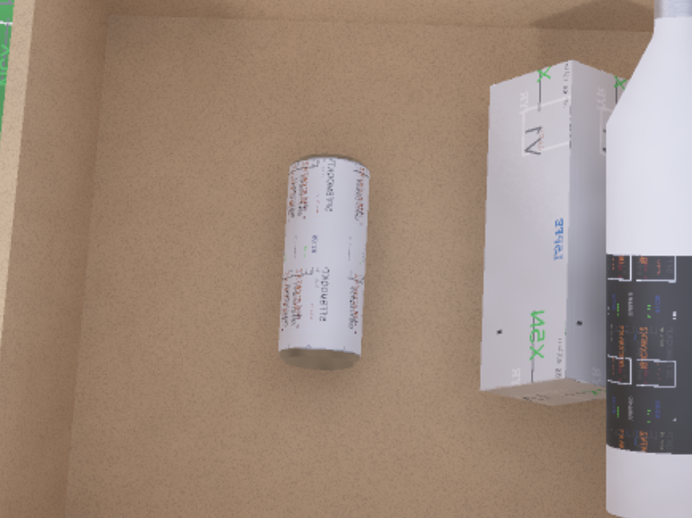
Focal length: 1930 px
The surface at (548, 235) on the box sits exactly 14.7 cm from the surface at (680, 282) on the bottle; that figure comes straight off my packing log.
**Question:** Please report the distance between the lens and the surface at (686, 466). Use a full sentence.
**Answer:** The surface at (686, 466) sits 150.6 cm from the camera.

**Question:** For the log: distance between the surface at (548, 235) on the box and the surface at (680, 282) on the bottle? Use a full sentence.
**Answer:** The direct distance between the surface at (548, 235) on the box and the surface at (680, 282) on the bottle works out to 14.7 cm.

